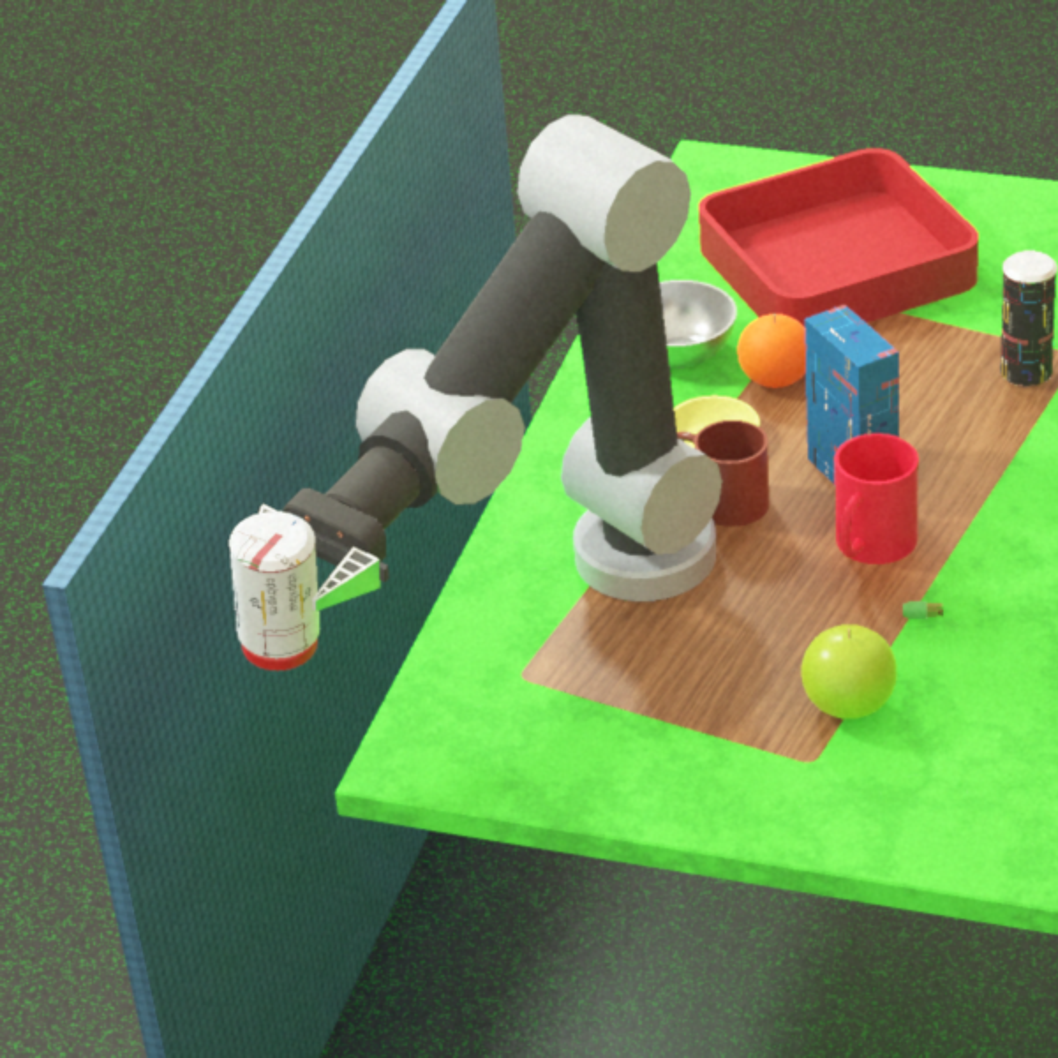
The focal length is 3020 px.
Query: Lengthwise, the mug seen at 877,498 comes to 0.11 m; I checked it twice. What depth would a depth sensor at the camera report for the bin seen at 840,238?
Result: 2.96 m
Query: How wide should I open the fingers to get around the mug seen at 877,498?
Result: 0.07 m
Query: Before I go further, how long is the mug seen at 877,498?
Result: 0.11 m
